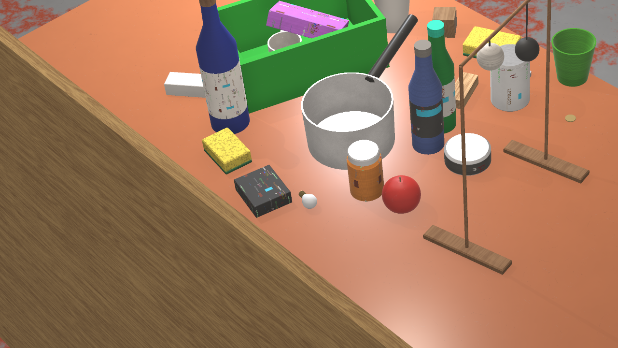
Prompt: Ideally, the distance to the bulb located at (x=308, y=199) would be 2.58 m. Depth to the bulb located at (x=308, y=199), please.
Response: Approx. 2.37 m.

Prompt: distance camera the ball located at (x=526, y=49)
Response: Approx. 2.15 m.

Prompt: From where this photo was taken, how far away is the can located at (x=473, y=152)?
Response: Approx. 2.4 m.

